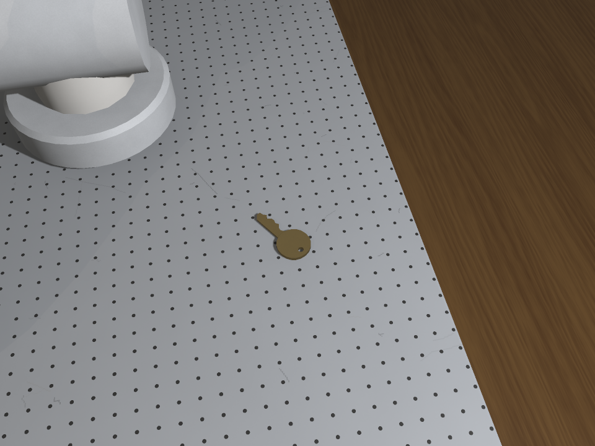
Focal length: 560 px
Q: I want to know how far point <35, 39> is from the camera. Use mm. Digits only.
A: 367
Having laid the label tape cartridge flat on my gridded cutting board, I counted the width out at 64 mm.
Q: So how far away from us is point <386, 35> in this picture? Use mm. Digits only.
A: 1847
